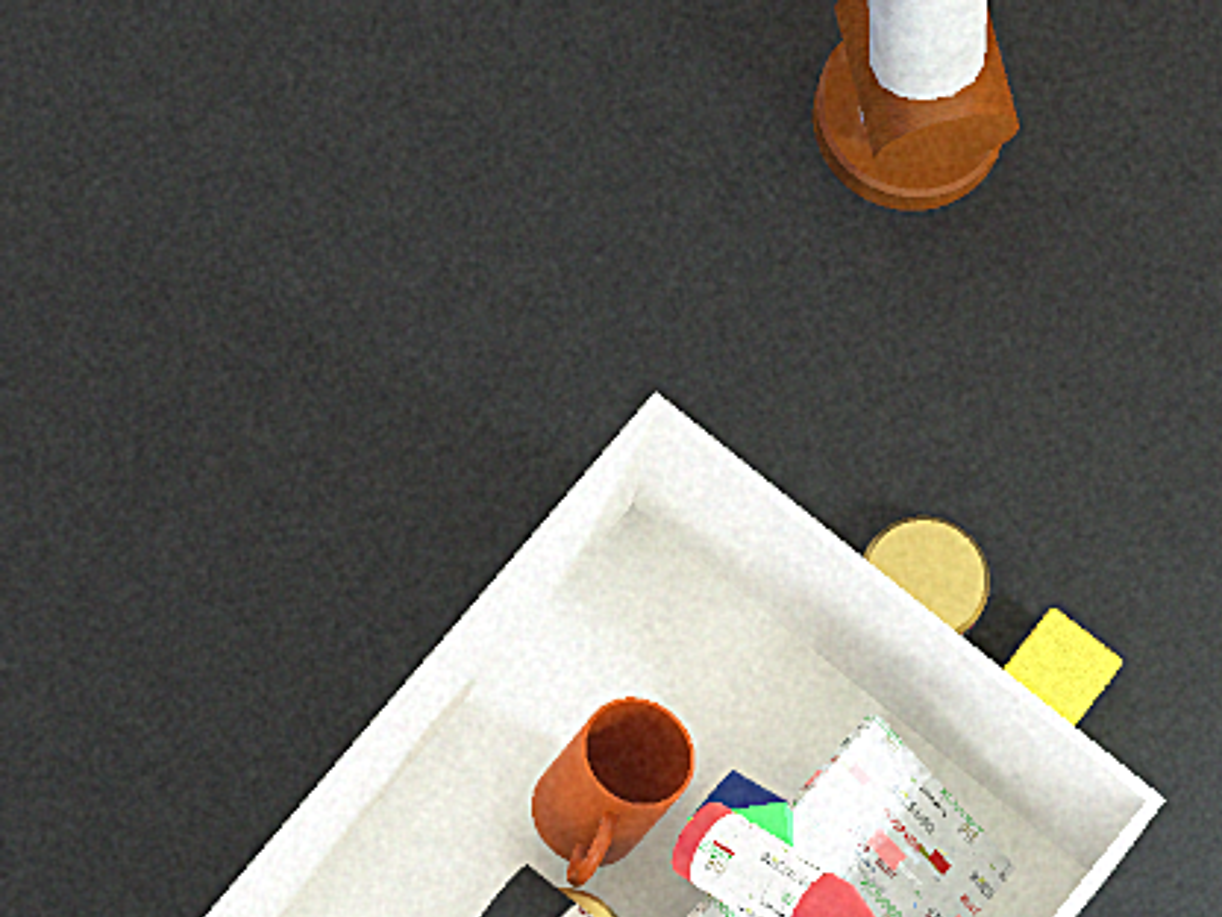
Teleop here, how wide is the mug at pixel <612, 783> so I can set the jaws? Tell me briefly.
About 0.07 m across.
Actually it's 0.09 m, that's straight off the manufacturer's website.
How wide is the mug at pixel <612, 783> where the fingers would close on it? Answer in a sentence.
The answer is 0.09 m.
